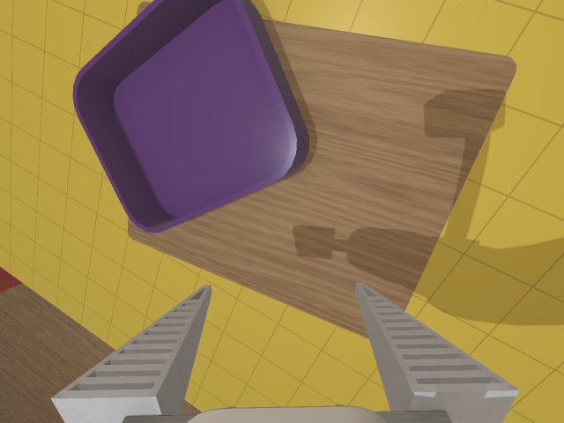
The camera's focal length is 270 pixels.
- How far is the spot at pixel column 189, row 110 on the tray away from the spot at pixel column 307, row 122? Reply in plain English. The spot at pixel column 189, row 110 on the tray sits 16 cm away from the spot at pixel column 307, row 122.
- It's 16 cm.
